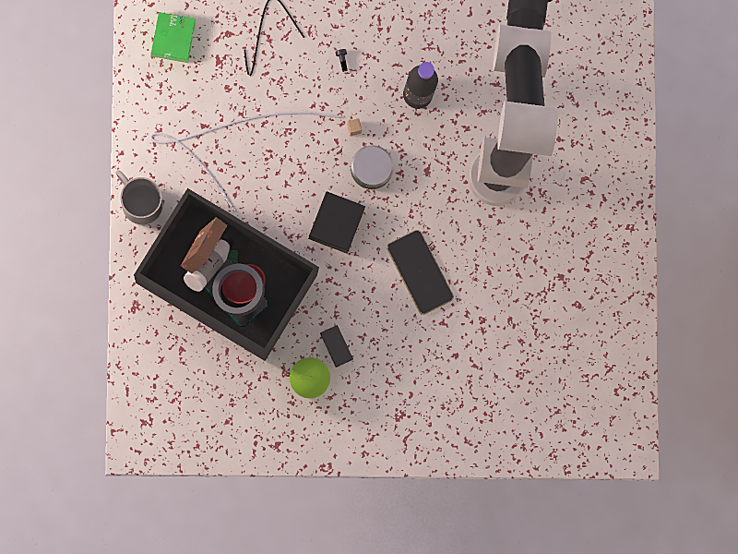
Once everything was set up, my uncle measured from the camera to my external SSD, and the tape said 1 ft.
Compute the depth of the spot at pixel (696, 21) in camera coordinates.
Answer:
20 ft
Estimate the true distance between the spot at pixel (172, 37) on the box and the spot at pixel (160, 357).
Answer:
2 ft
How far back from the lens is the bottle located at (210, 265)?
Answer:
17 ft
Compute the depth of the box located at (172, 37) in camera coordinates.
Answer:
17 ft
